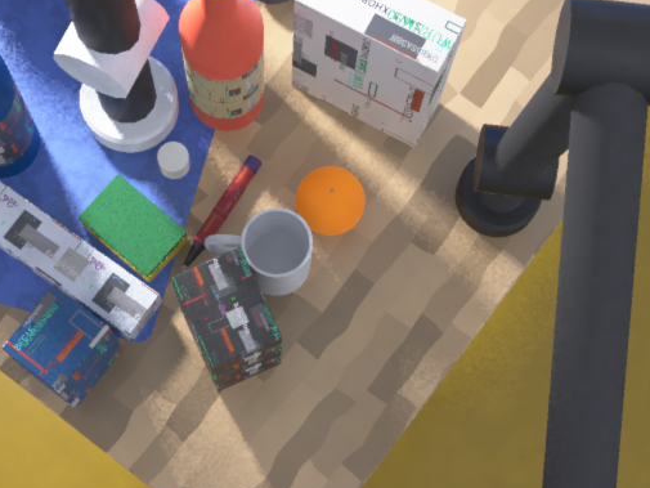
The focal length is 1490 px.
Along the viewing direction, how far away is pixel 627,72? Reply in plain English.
36.7 in from the camera.
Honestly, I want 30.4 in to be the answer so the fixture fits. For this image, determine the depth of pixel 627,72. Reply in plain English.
36.7 in from the camera.
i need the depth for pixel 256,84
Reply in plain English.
55.8 in, roughly.
